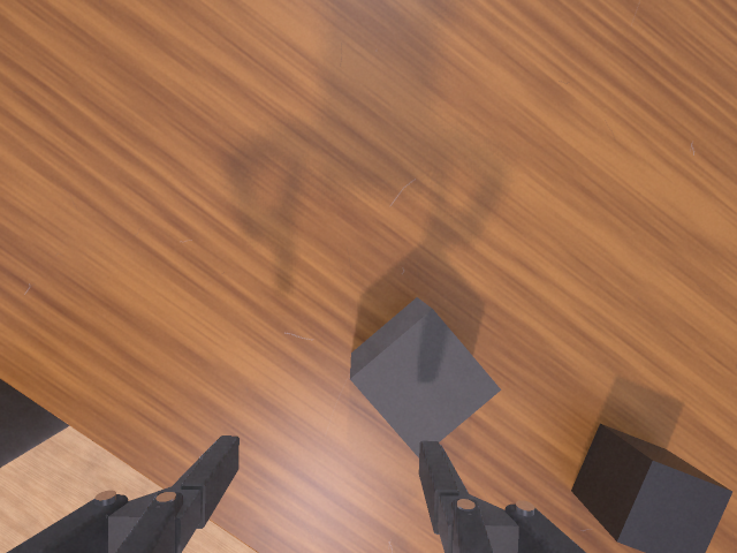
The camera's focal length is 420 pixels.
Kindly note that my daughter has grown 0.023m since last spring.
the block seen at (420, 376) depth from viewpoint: 0.18m
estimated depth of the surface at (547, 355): 0.23m
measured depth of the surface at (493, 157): 0.22m
